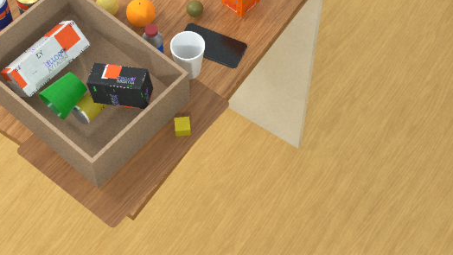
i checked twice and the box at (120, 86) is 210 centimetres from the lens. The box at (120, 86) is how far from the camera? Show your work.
Depth = 210.0 cm (given)
So the depth is 210.0 cm.
